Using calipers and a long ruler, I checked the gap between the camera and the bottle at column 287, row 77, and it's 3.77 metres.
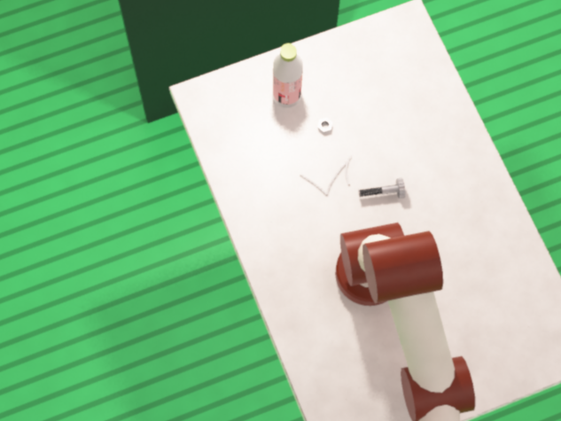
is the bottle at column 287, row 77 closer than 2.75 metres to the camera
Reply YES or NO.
NO
